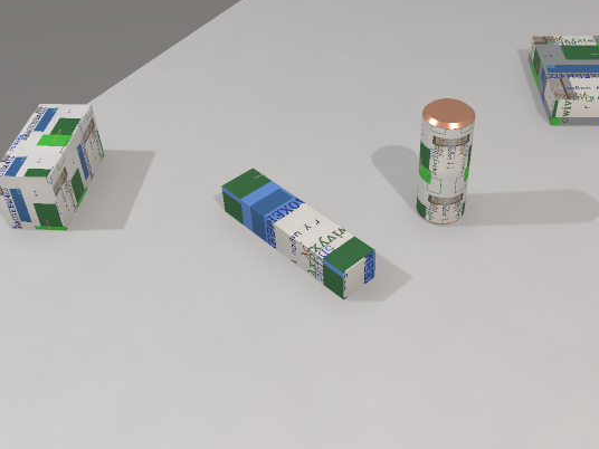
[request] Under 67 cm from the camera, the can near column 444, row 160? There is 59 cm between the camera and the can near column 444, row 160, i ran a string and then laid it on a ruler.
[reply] yep
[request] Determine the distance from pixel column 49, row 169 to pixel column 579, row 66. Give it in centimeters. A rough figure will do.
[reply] I get 52 cm.
